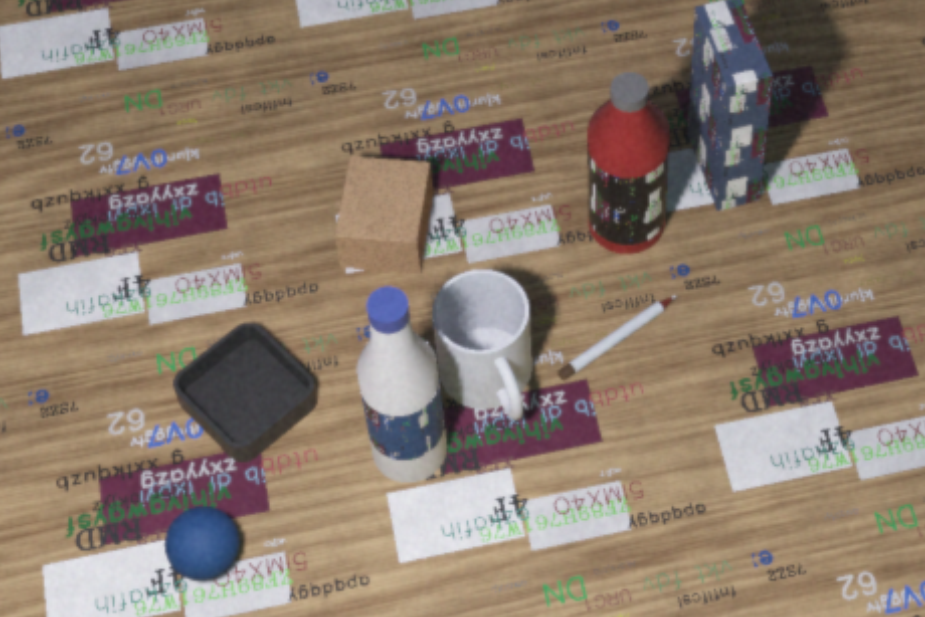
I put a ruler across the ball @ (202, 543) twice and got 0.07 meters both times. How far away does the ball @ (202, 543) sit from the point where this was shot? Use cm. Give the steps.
True size = 7.0 cm (given)
Edge pixels: (165, 543), (238, 543)
Apparent size = 238 − 165 = 73 px
Focal length ≈ 2190 px
Depth = focal length × true size ÷ apparent size = 2190 × 7.0 ÷ 73 = 210.0 cm
